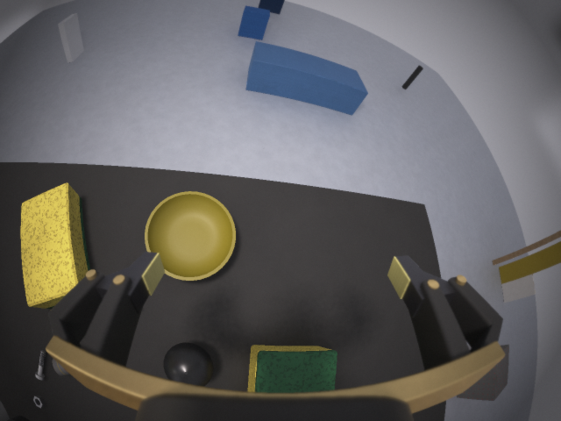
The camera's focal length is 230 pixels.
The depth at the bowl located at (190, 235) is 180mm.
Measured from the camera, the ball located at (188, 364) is 113mm away.
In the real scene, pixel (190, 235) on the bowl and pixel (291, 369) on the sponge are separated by 131mm, point to point.
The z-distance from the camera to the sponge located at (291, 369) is 131mm.
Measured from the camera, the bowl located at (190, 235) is 180mm away.
